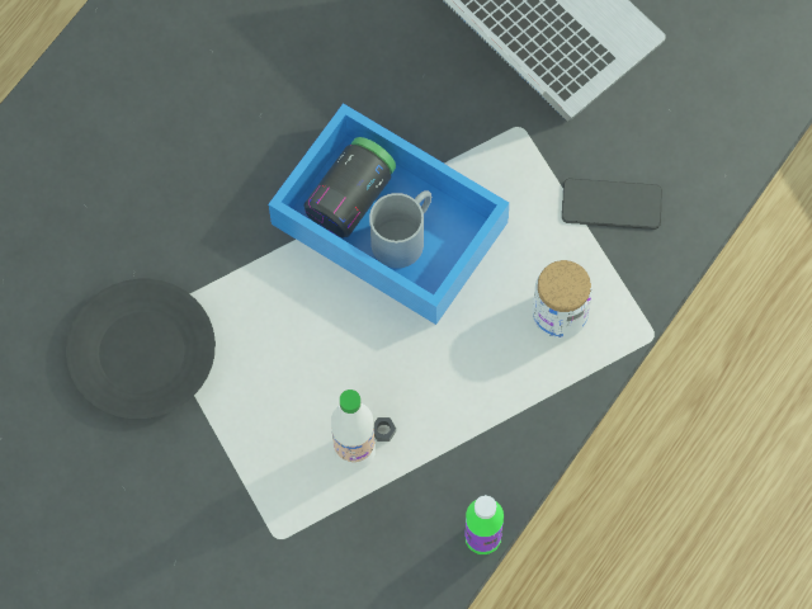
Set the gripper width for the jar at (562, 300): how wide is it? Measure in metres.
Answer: 0.08 meters or so.
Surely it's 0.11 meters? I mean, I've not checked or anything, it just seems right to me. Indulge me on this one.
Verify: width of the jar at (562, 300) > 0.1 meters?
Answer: no
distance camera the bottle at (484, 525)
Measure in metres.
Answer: Maybe 3.32 meters.
